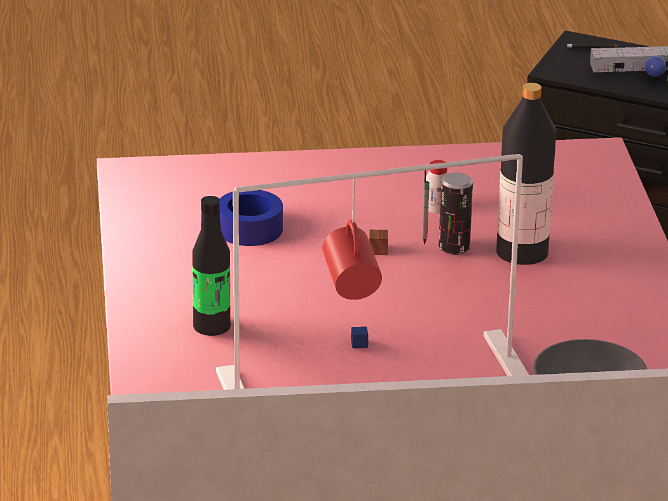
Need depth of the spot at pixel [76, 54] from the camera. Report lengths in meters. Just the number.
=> 6.77
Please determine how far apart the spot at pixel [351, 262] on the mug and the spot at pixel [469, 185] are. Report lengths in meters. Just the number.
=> 0.5
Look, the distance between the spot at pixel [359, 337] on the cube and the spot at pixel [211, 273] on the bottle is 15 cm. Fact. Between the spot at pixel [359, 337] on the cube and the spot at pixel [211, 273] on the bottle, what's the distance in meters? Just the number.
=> 0.15
